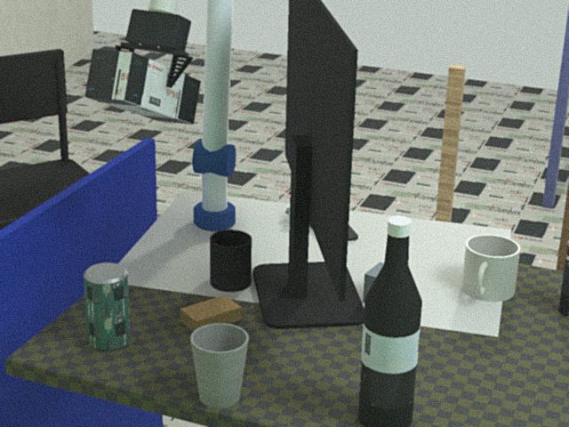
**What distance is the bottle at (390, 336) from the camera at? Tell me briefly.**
Roughly 1.38 meters from the viewpoint.

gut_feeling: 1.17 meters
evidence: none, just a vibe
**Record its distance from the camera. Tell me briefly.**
The depth is 1.38 meters.

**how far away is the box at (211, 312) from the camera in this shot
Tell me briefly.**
Roughly 1.69 meters.

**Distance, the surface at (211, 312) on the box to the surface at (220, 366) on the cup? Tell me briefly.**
Looks like 0.25 meters.

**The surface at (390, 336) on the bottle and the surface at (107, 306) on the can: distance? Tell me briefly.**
About 0.45 meters, straight-line.

